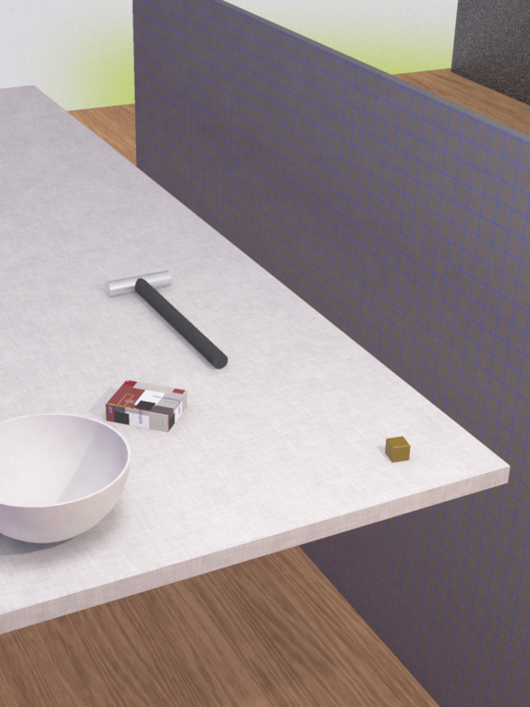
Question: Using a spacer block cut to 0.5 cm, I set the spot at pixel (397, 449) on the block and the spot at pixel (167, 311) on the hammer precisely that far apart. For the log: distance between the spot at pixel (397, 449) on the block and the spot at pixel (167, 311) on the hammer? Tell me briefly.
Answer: It looks closer to 0.5 m, so I'd double-check that 0.5 cm.

